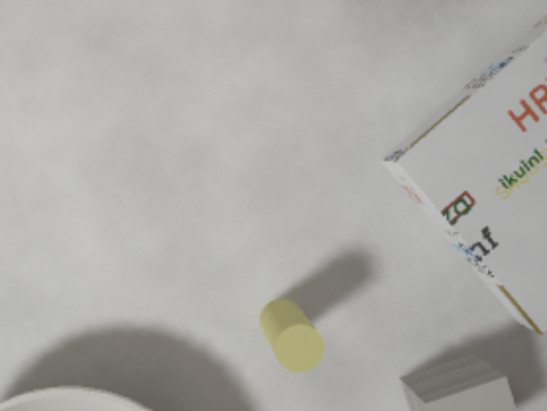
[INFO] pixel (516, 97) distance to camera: 388 mm
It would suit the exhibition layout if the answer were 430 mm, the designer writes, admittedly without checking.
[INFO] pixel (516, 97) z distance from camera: 388 mm
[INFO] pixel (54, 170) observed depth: 384 mm
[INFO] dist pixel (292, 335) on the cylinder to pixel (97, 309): 109 mm
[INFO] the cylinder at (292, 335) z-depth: 353 mm
